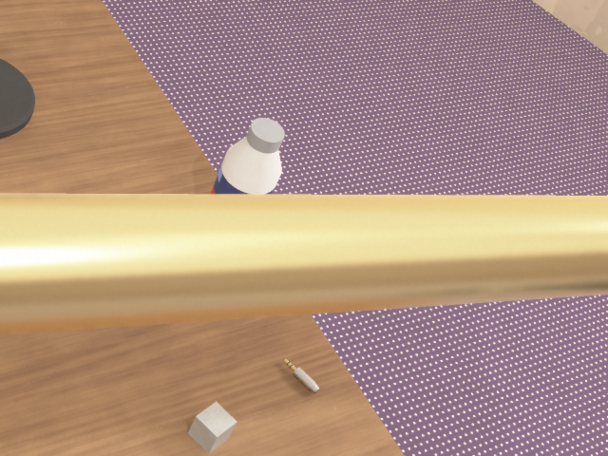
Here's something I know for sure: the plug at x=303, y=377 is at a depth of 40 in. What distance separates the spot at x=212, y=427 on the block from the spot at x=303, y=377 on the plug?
Straight line: 4.5 in.

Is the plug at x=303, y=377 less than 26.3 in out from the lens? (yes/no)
No

